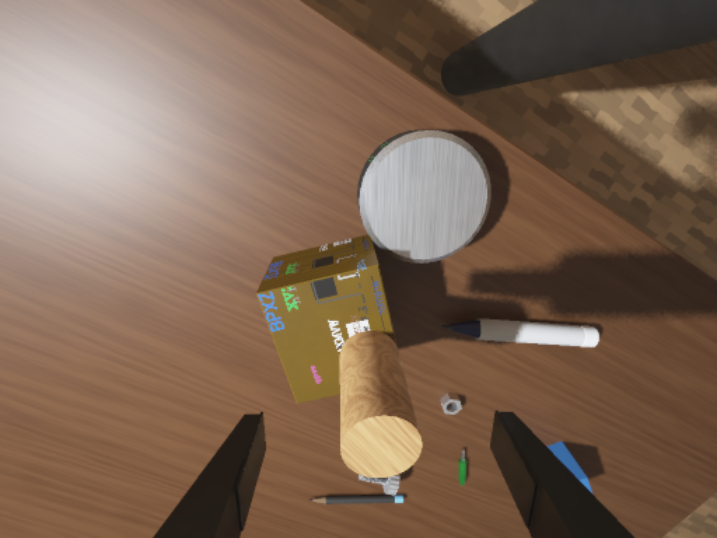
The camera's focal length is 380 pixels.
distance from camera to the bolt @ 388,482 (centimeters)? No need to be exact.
around 35 centimeters

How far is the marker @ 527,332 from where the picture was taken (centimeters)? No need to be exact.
around 30 centimeters

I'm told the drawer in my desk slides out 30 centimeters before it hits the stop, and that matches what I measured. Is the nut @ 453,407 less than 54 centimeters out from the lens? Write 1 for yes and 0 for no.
1

